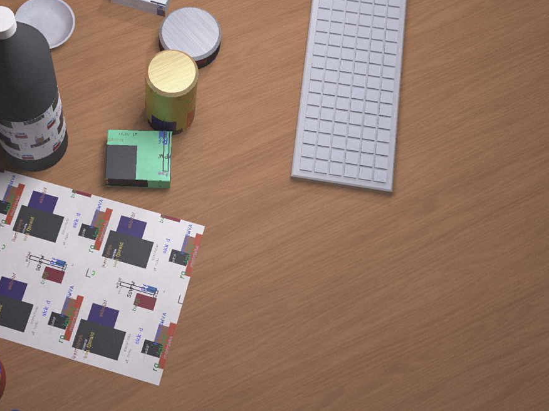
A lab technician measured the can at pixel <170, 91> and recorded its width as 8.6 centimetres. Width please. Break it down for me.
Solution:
True size = 8.6 cm (your figure)
There's nothing to calculate: the width is 8.6 cm.
